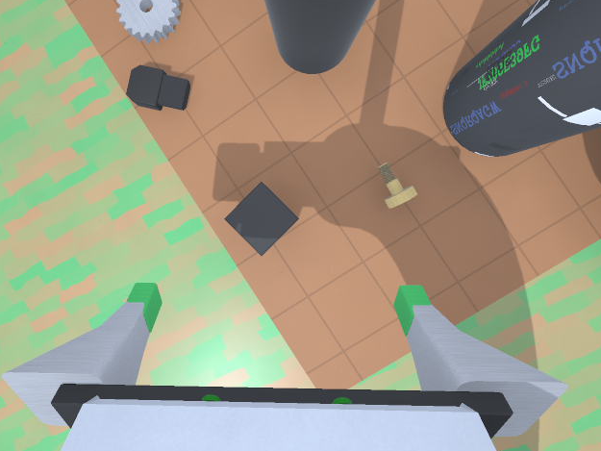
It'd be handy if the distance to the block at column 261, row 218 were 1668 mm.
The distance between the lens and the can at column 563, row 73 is 137 mm.
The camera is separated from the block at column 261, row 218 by 194 mm.
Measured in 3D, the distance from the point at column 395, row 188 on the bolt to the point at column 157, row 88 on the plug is 172 mm.
